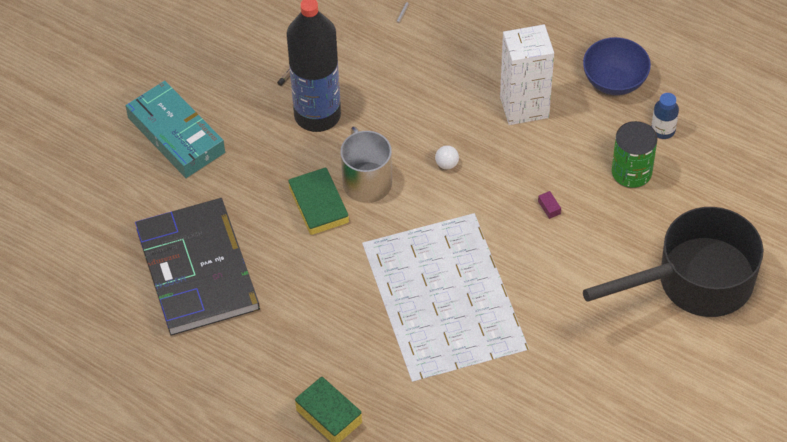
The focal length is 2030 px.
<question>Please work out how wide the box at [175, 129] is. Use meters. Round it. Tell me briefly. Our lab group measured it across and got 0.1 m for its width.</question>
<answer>Using the given value, 0.1 m.</answer>
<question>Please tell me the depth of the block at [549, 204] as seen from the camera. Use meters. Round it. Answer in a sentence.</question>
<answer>The camera is 3.7 m from the block at [549, 204].</answer>
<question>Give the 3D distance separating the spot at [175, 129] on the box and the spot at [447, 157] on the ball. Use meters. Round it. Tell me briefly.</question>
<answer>Straight line: 0.5 m.</answer>
